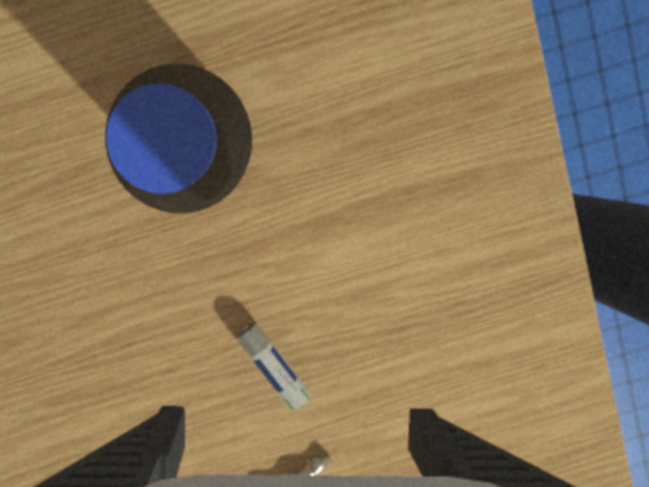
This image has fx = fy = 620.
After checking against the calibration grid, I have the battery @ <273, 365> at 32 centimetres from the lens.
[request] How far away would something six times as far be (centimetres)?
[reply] 192 centimetres
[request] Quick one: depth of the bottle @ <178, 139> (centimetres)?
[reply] About 17.1 centimetres
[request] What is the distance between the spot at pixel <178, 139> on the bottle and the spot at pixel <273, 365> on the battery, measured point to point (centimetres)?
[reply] About 17.6 centimetres
